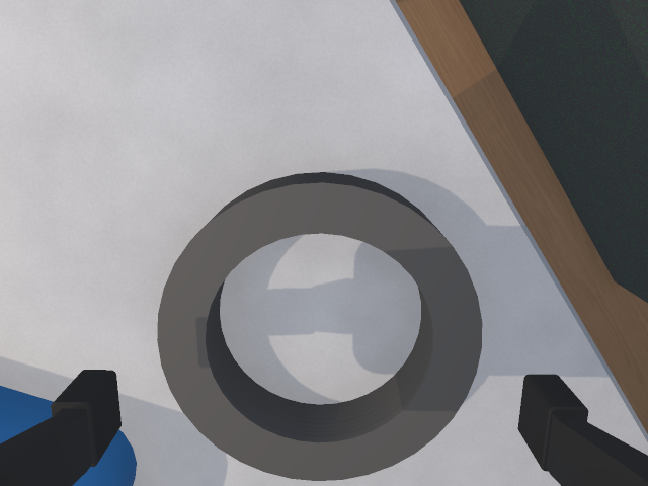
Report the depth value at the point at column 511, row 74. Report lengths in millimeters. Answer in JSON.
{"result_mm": 910}

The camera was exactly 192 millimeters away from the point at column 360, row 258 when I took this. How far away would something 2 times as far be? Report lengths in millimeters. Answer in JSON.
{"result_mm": 384}

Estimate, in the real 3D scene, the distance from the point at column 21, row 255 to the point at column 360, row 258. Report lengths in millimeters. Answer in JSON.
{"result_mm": 124}

